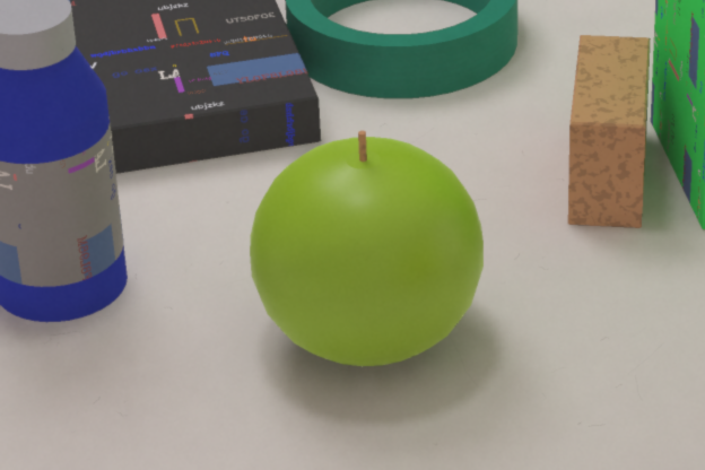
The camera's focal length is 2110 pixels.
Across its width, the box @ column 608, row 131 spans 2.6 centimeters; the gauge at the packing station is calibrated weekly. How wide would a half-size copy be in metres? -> It works out to 0.013 metres.
